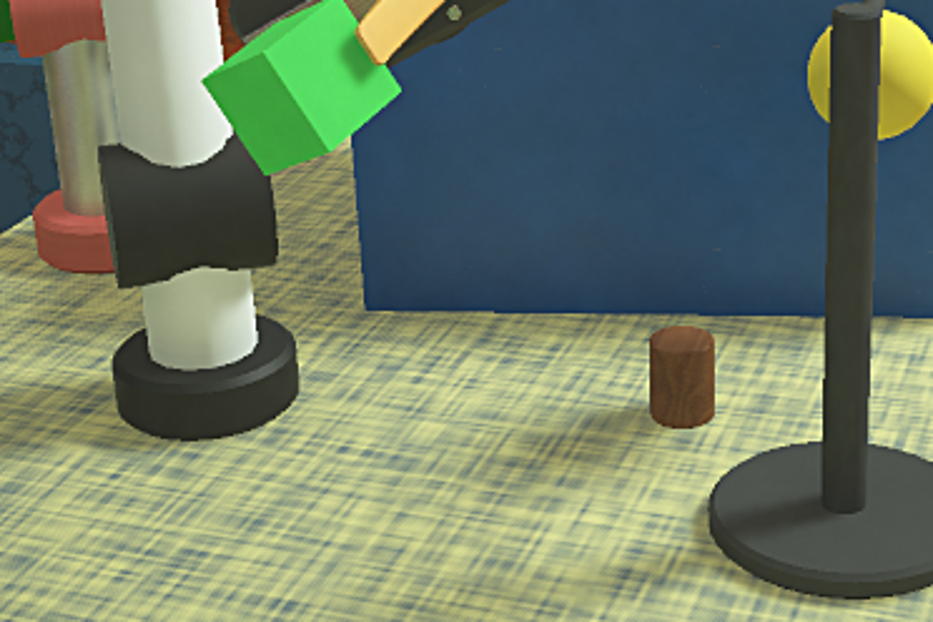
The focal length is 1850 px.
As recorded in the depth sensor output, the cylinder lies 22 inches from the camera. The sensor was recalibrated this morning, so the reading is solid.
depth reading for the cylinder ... 22 inches
